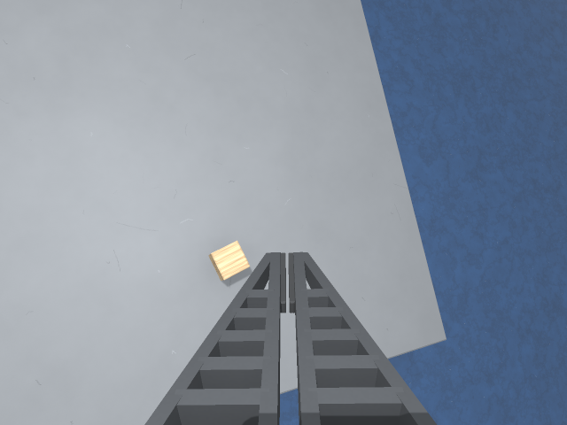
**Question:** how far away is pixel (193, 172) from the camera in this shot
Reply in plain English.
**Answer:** Around 0.409m.

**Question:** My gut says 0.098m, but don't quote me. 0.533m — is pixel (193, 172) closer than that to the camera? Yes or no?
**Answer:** Yes

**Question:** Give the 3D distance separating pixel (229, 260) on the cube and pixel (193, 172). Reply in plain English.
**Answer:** That's roughly 0.114m.

